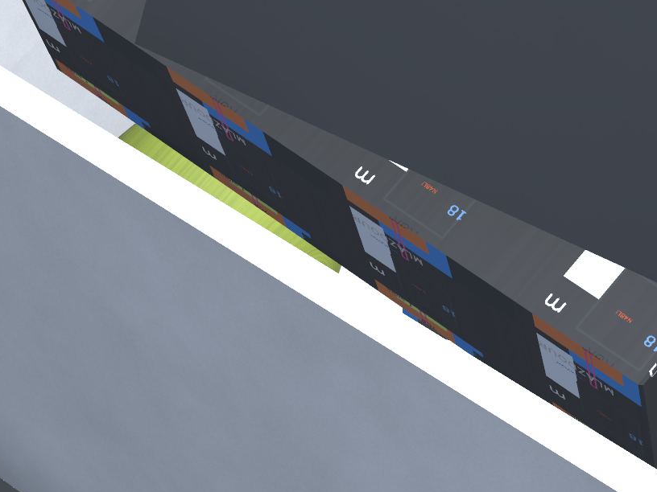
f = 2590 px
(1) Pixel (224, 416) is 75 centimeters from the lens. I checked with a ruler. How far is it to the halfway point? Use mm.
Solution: Going by the figure you gave, it's 375 millimeters.
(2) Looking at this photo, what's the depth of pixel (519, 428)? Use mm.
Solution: The camera is 646 millimeters from pixel (519, 428).
